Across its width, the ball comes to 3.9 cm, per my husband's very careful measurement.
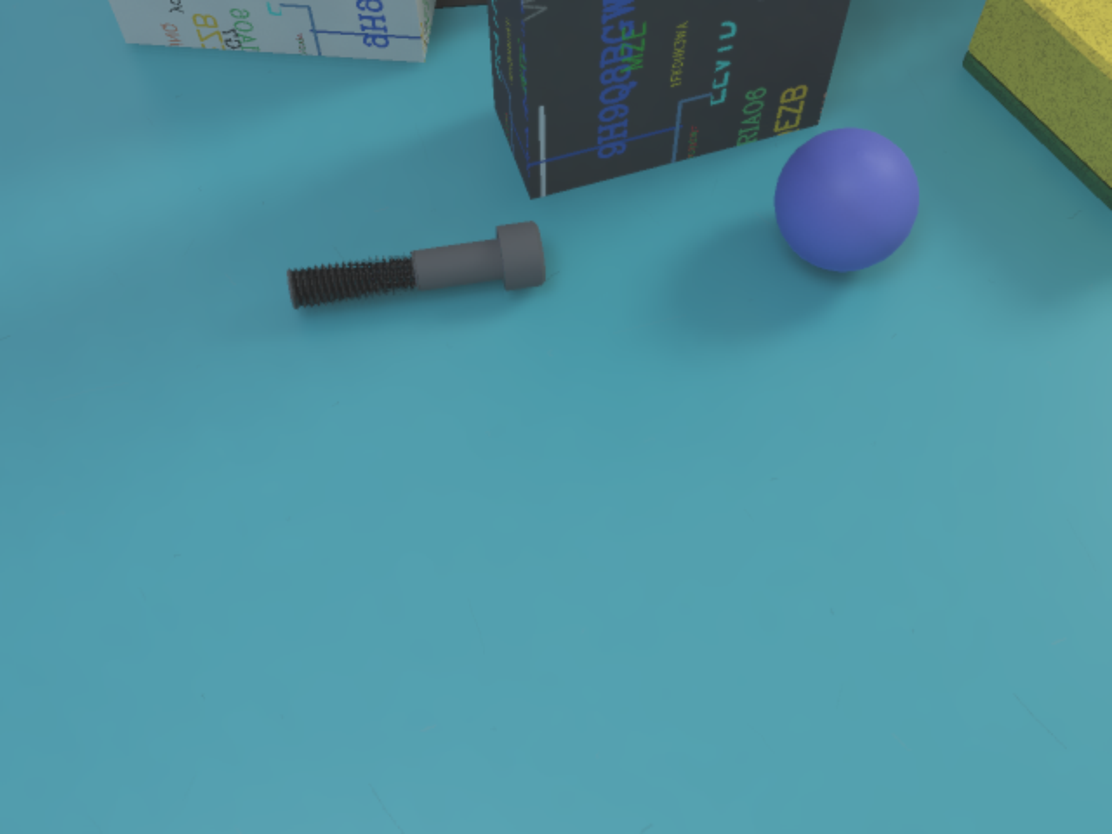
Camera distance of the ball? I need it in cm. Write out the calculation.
True size = 3.9 cm (your figure)
Edge pixels: (774, 199), (918, 199)
Size in the image = 918 - 774 = 144 px
Focal length ≈ 1280 px
Distance from the camera = focal length * true size / size in the image = 1280 * 3.9 / 144 = 34.7 cm
